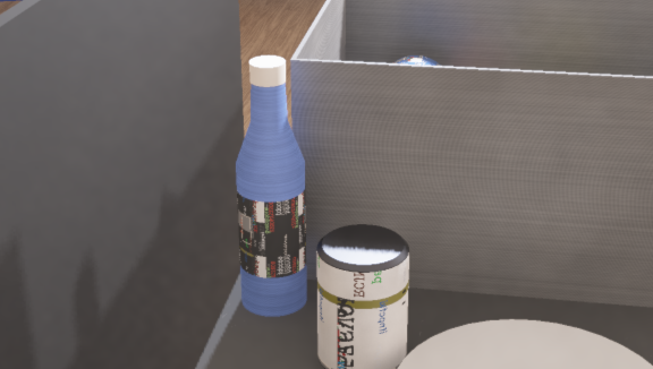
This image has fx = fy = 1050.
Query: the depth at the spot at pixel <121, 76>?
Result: 151.2 centimetres or so.
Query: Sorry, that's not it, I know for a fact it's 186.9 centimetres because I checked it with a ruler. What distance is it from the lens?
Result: That's 186.9 centimetres.
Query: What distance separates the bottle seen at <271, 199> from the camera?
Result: It's 110.8 centimetres away.
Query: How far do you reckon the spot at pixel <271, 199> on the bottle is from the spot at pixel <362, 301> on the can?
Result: Straight line: 16.3 centimetres.
